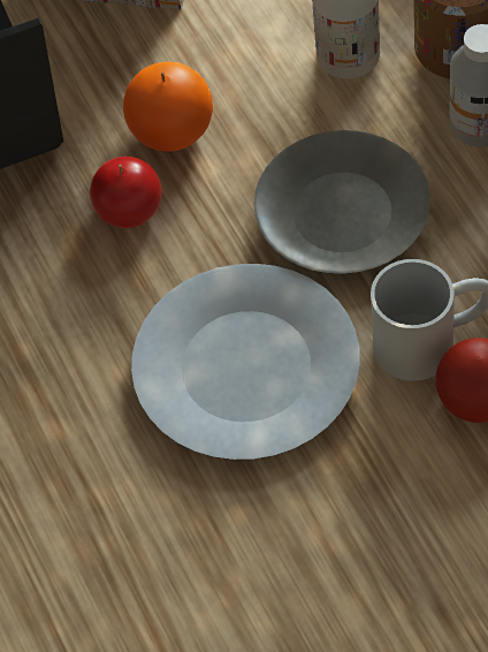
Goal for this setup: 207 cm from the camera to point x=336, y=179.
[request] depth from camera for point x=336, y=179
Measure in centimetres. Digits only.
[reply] 185
